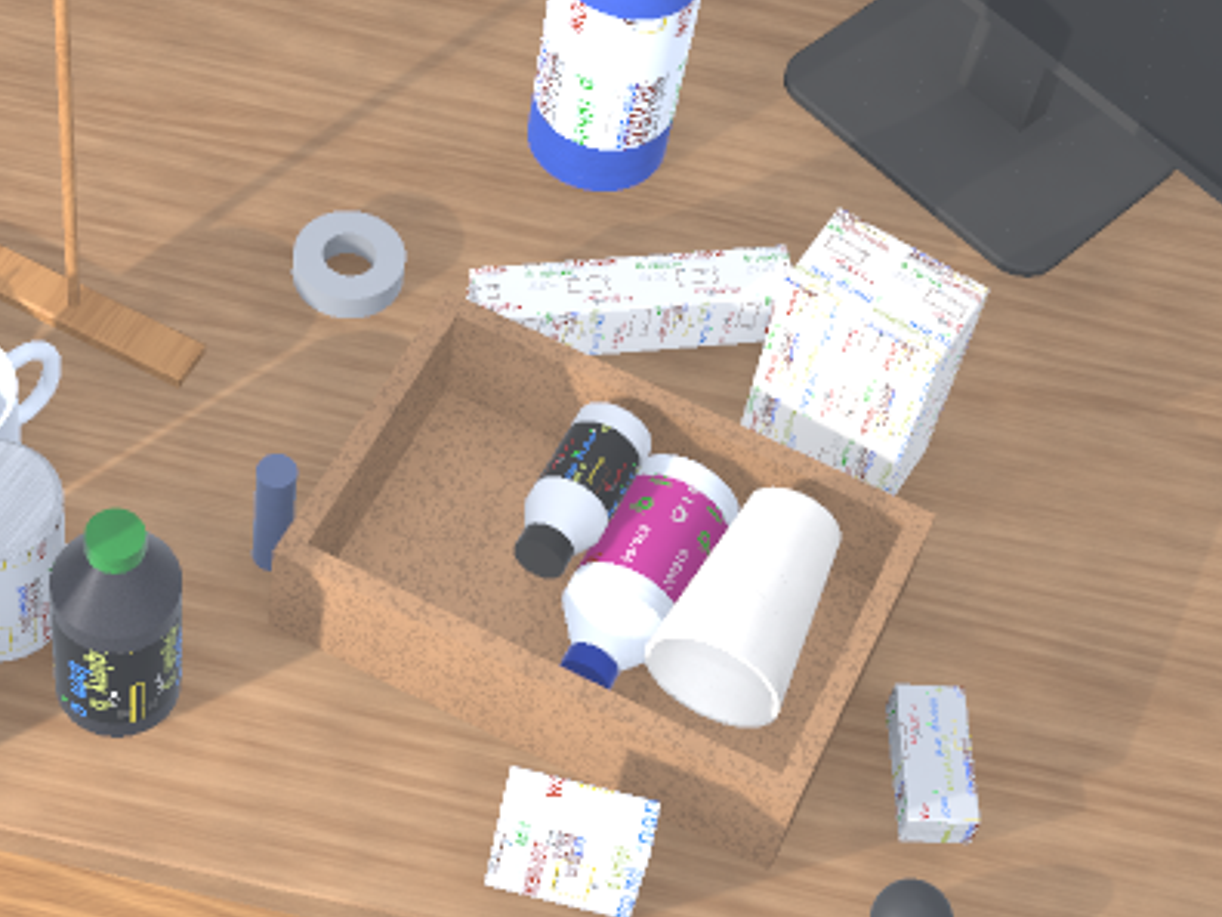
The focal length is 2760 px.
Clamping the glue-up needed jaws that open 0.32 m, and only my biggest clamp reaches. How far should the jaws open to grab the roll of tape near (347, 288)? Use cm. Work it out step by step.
Distance from the camera: about 163.2 cm
Edges: (294, 263), (402, 263)
Apparent span = 402 - 294 = 108 px
True span = distance from the camera * apparent span / focal length = 163.2 * 108 / 2760 = 6.4 cm
